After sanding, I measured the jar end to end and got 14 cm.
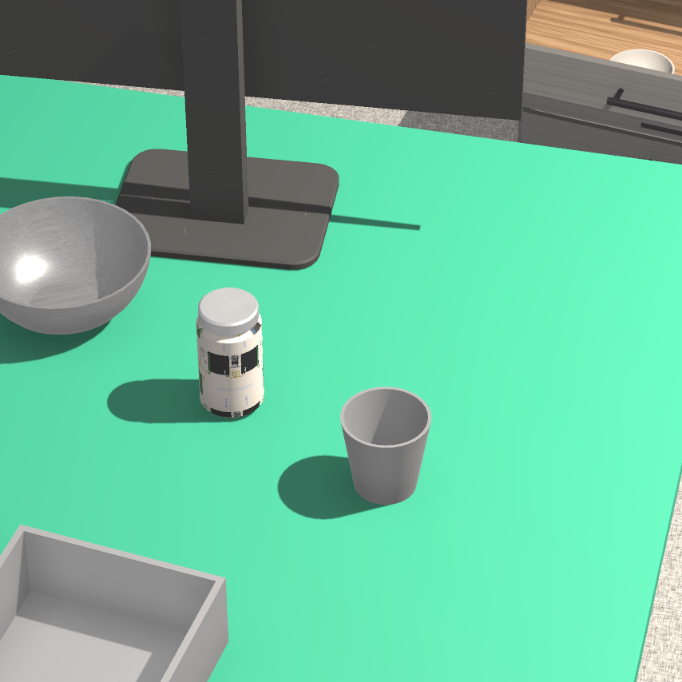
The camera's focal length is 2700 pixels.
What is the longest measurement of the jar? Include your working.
True size = 14.0 cm (from the question)
Answer: 14.0 cm
